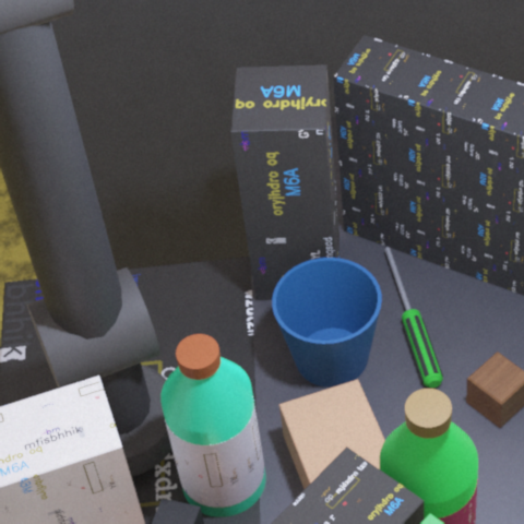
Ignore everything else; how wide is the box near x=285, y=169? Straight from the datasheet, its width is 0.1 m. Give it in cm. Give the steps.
Physical span = 10.0 cm, as given
No estimate is needed, so the answer is 10.0 cm.
